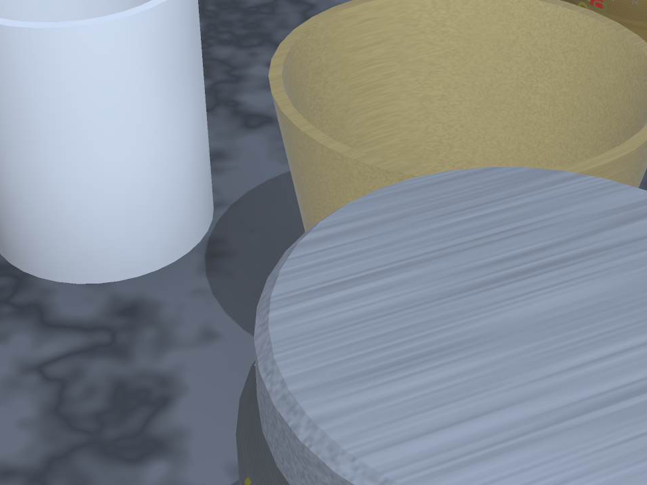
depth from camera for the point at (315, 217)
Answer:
265 mm
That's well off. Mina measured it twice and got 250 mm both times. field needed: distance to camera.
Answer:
250 mm
